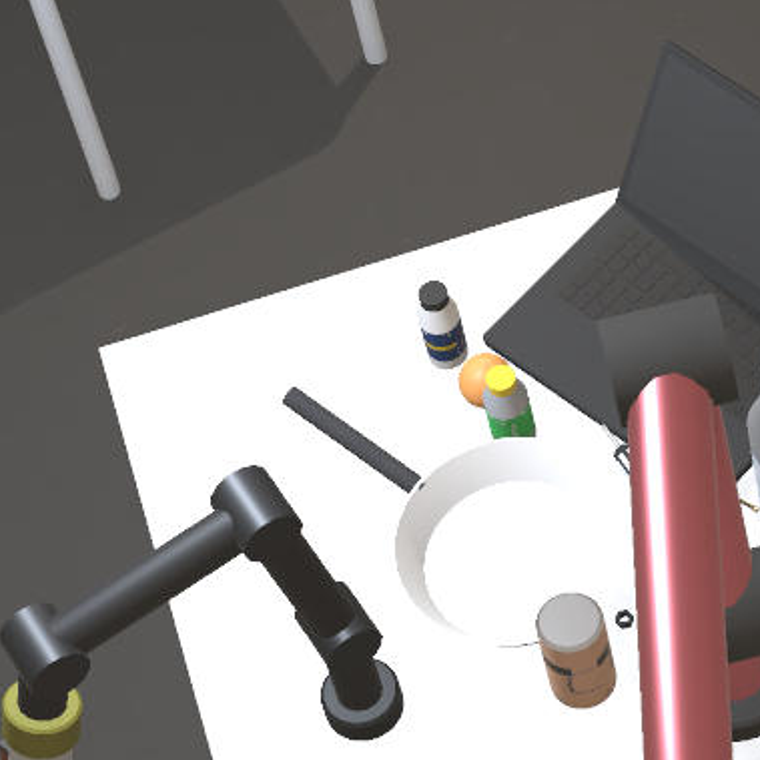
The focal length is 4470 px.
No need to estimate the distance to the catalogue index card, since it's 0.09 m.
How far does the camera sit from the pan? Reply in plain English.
Around 4.49 m.
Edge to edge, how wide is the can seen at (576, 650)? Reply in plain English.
That'd be about 0.06 m.
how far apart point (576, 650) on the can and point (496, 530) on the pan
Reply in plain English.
Straight line: 0.26 m.
